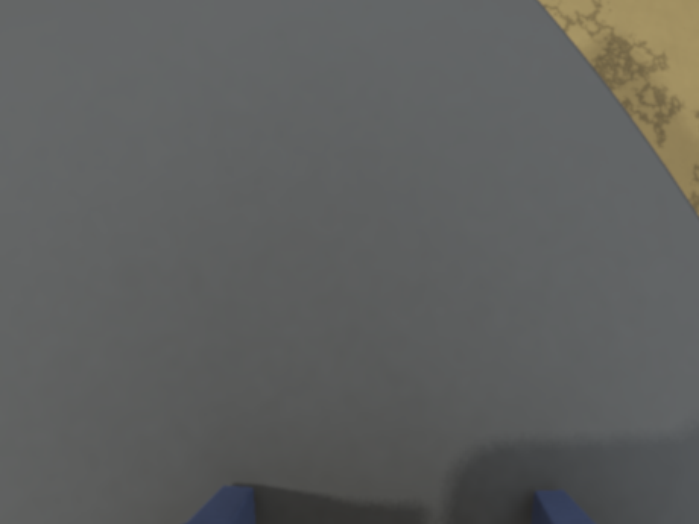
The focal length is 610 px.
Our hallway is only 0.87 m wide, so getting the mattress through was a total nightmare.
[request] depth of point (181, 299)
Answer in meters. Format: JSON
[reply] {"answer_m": 0.15}
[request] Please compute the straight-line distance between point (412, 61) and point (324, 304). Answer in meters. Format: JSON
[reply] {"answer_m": 0.068}
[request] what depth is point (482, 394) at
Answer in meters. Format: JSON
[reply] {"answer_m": 0.142}
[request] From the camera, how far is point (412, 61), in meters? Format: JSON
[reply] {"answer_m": 0.155}
